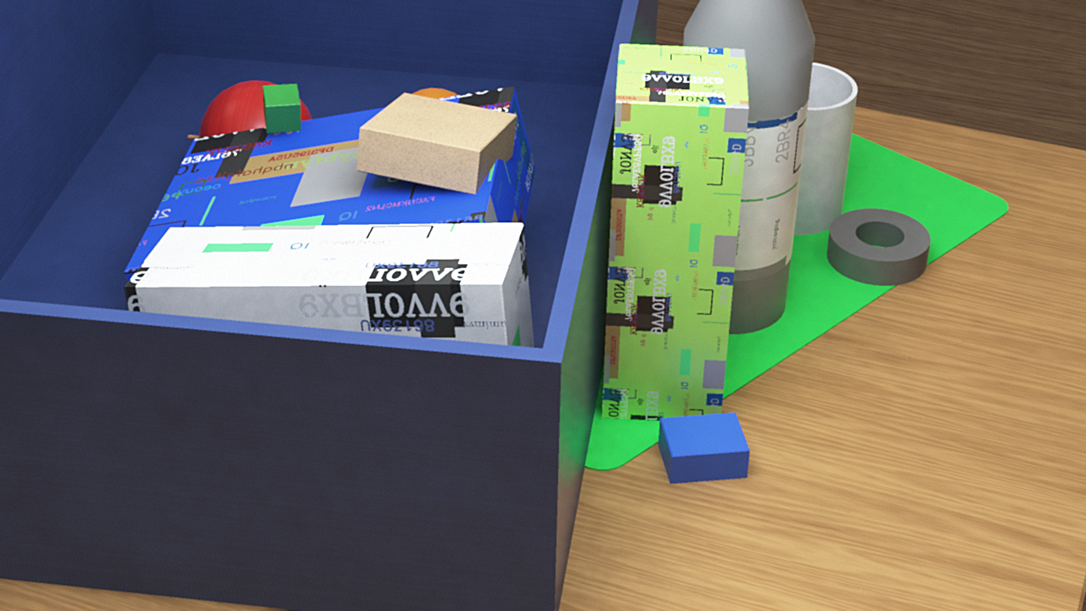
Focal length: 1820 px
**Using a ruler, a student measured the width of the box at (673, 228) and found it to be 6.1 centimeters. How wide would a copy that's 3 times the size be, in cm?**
18.3 centimeters.

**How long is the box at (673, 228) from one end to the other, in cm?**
19.2 centimeters.

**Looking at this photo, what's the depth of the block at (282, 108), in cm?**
100.1 centimeters.

